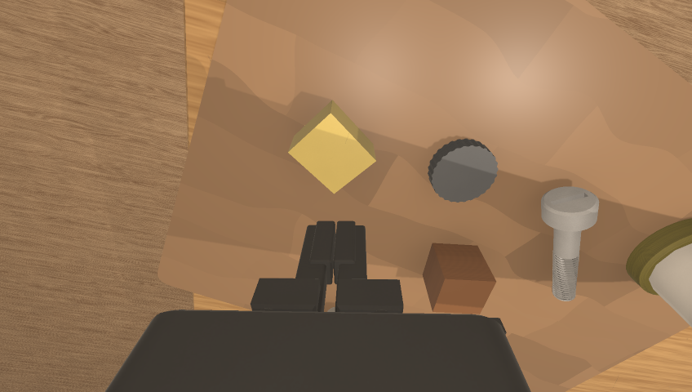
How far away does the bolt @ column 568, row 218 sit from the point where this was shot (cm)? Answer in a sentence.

In camera coordinates, the bolt @ column 568, row 218 has a depth of 24 cm.

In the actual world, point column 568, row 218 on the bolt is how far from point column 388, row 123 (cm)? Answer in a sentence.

In the real scene, point column 568, row 218 on the bolt and point column 388, row 123 are separated by 16 cm, point to point.

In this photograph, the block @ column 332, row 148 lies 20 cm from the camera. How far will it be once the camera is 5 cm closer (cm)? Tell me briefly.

That would be 15 cm.

